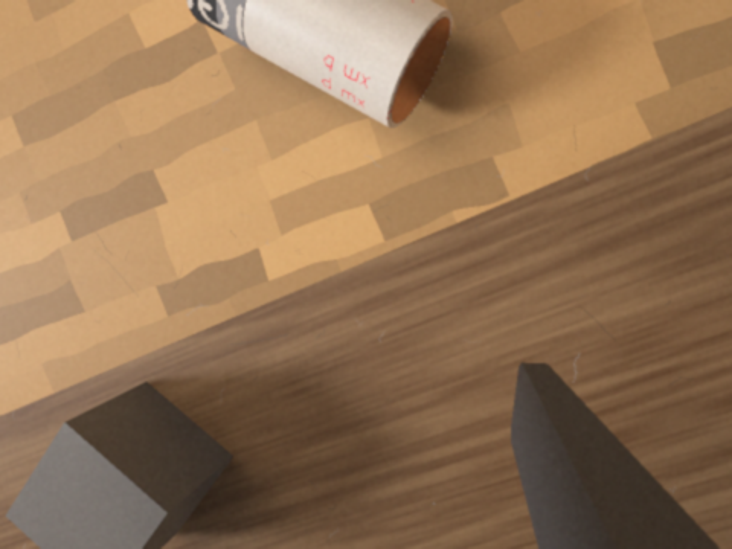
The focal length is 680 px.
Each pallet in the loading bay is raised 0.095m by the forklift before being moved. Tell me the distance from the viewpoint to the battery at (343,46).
It's roughly 0.131m from the lens.
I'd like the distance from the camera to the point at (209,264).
Its depth is about 0.175m.
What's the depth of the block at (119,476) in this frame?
Around 0.152m.
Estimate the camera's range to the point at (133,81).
Estimated at 0.173m.
